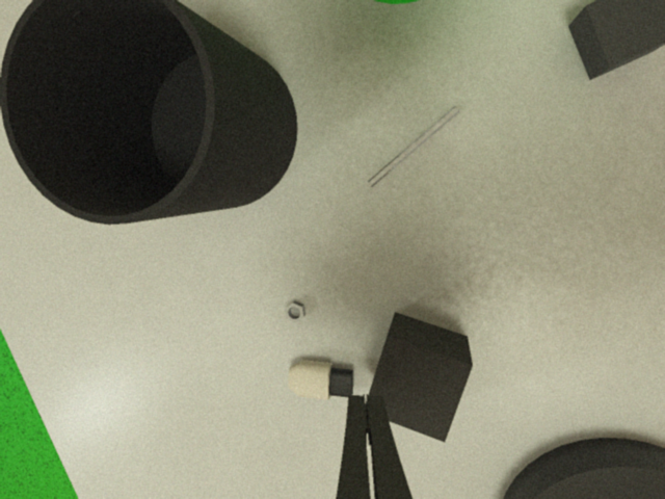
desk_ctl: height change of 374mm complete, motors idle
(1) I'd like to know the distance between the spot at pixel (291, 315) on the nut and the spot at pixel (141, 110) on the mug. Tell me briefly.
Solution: My estimate is 132mm.
